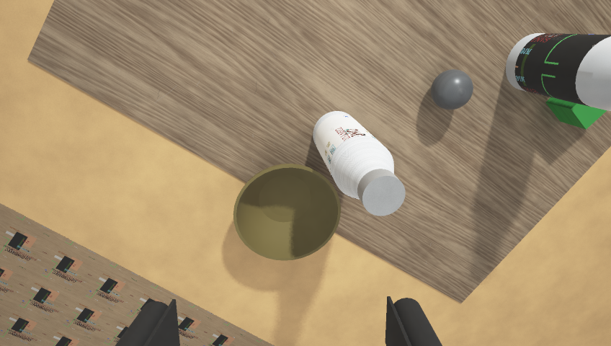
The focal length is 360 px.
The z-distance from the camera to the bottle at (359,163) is 0.266 m.
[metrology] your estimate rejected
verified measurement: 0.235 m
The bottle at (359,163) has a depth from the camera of 0.235 m.
